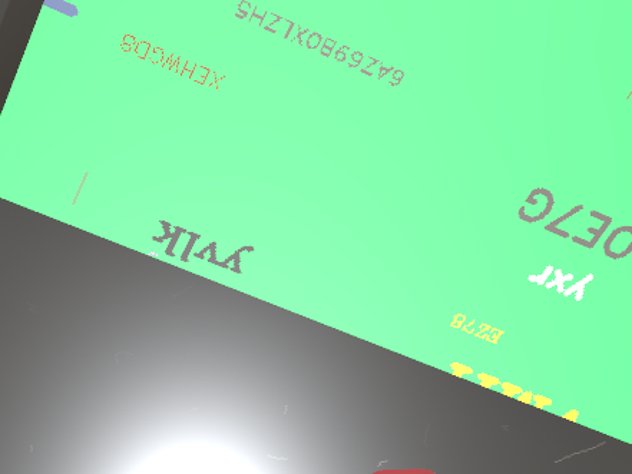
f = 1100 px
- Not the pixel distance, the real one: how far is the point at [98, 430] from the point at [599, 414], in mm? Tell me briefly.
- roughly 100 mm
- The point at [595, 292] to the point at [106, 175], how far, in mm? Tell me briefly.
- The distance is about 89 mm.
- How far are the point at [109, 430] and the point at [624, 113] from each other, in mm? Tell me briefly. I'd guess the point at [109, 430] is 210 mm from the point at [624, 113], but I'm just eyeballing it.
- That's roughly 119 mm.
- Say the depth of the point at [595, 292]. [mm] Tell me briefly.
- Looks like 200 mm.
